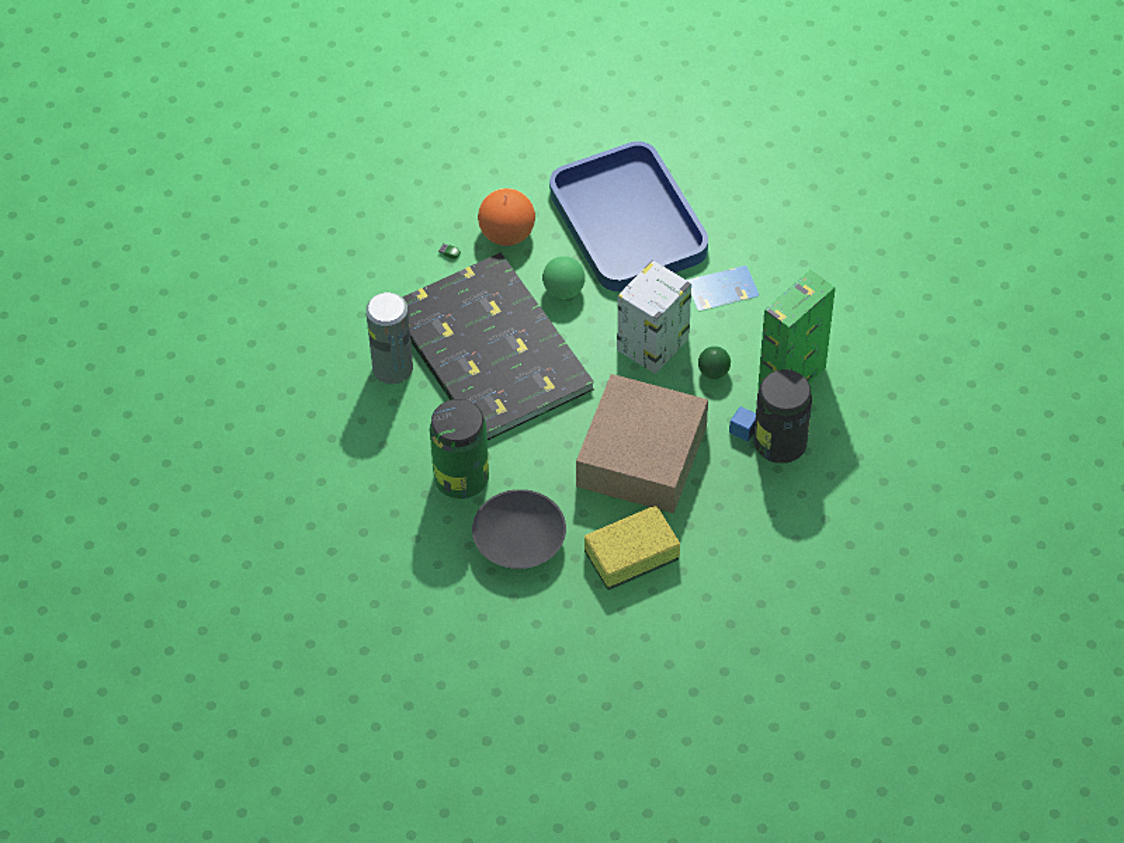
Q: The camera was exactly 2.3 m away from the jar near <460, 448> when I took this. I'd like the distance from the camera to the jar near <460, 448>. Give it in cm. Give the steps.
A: Depth ≈ 230.0 cm (as stated)
There's nothing to calculate: the depth is 230.0 cm.
